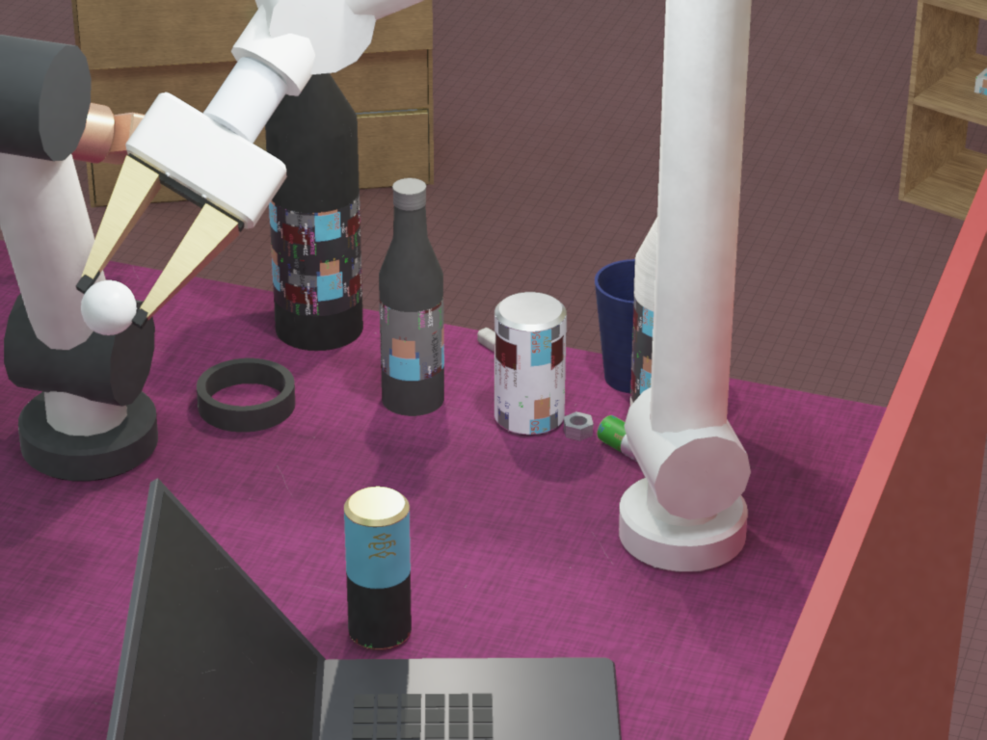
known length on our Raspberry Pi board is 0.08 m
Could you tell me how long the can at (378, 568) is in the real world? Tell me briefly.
Around 0.14 m, longest side.

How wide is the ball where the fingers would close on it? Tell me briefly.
Somewhere near 0.04 m.

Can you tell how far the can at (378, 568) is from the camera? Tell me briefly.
2.1 m.

